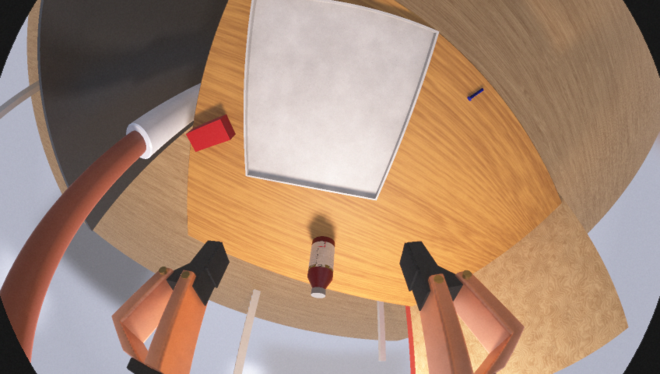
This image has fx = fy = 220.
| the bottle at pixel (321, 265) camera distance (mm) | 432 |
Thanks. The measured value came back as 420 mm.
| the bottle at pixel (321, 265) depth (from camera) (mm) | 420 |
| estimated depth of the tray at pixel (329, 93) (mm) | 278 |
